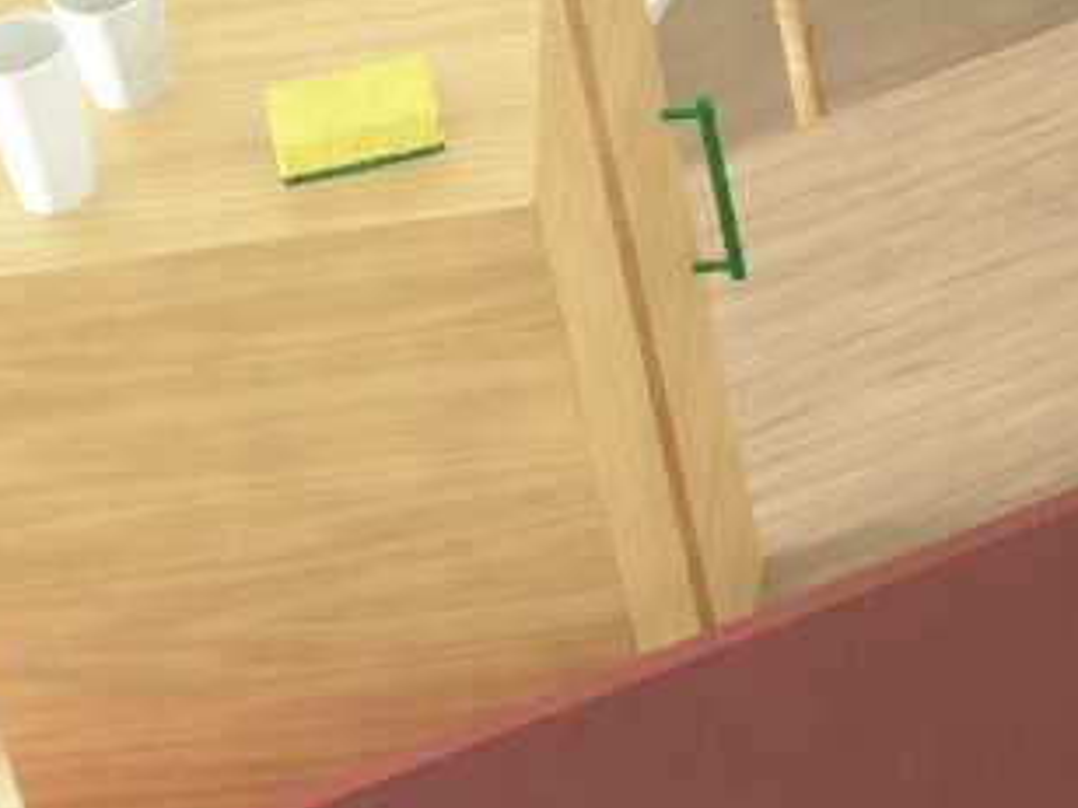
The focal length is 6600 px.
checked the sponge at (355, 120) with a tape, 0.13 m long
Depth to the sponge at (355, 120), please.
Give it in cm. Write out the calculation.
Physical span: about 13.0 cm (your figure)
Edge pixels: (273, 138), (437, 102)
Span in the image = sqrt((437 - 273)^2 + (138 - 102)^2) = 168 px
Distance from the camera = focal length * physical span / span in the image = 6600 * 13.0 / 168 = 510.7 cm
